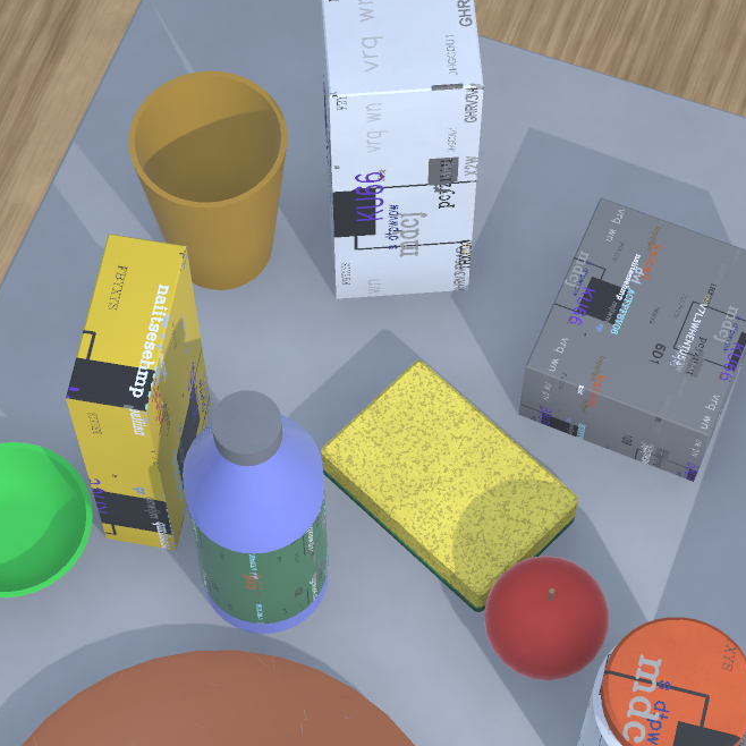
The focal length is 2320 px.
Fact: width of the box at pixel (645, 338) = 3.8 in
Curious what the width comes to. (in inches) The stated value is 3.8 in.
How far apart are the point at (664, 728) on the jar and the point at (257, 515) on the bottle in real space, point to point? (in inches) Straight line: 7.9 in.
